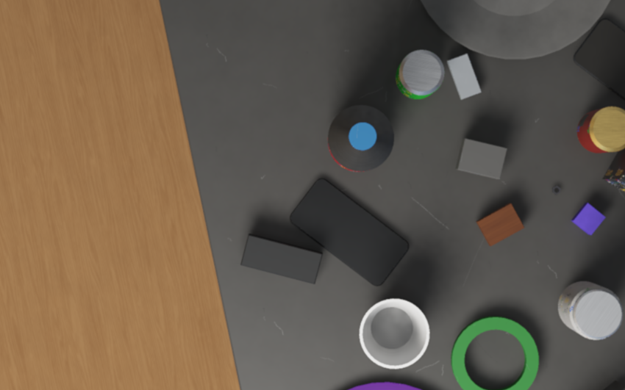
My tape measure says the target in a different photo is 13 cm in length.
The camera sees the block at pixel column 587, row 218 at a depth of 263 cm.
